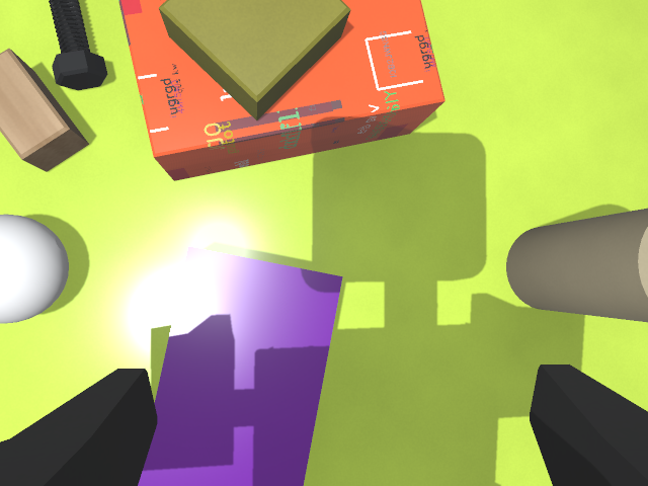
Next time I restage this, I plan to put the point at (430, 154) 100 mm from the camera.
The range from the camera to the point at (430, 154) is 204 mm.
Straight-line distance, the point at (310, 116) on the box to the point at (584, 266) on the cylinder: 97 mm.
